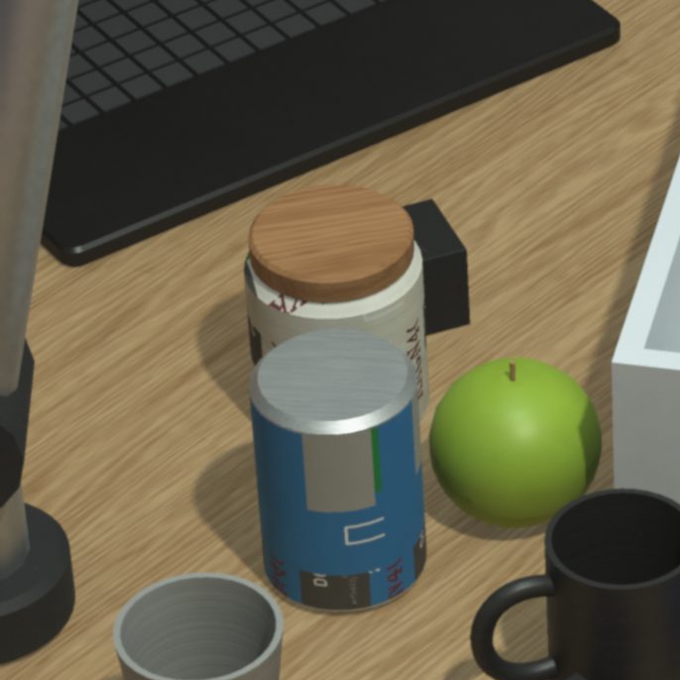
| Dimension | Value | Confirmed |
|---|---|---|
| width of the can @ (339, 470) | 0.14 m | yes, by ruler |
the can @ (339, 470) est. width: 0.14 m.
